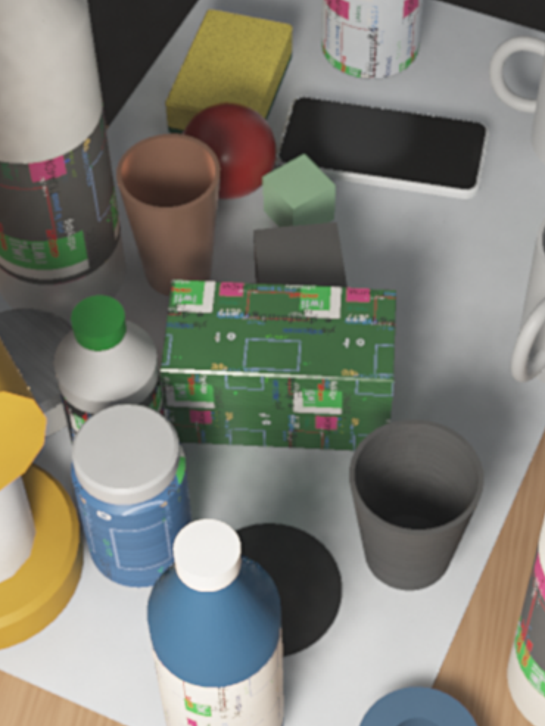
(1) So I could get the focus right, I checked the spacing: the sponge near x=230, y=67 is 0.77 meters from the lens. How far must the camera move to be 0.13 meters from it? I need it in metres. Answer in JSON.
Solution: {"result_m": 0.64}
